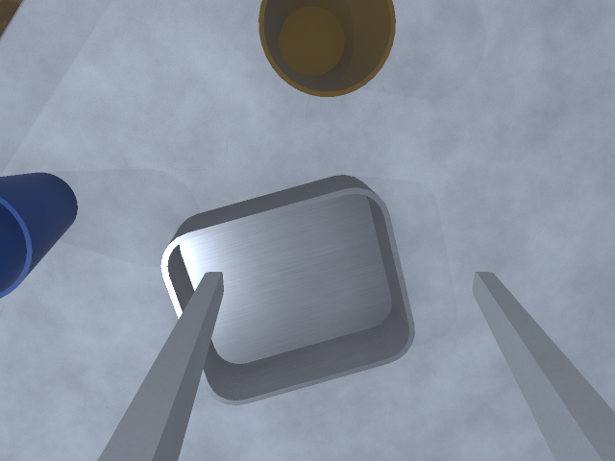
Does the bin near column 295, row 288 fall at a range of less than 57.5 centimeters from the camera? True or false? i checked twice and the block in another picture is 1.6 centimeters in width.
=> True.
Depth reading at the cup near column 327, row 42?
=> About 39 centimeters.
